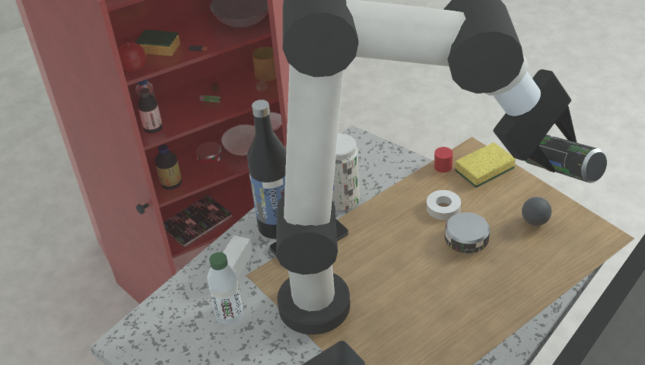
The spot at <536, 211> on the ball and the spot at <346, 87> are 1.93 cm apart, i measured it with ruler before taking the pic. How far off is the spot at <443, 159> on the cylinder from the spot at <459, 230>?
0.21 meters
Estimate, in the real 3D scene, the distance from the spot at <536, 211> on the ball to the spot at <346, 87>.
About 1.93 meters, going by the photo. Is 1.93 cm a typo?
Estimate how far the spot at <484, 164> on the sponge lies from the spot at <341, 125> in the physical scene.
1.56 meters
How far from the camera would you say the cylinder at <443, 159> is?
1.76 meters
